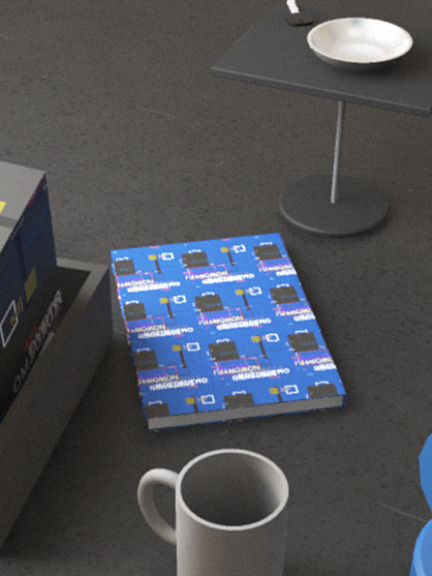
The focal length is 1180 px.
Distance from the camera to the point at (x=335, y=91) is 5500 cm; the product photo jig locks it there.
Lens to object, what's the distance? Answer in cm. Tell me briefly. I think there's been a mix-up: it looks like 102.4 cm, not 5500 cm.
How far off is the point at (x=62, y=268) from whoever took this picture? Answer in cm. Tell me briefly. About 97.2 cm from the camera.
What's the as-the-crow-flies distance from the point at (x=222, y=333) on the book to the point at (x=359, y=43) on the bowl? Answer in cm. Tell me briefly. I'd say 30 cm.
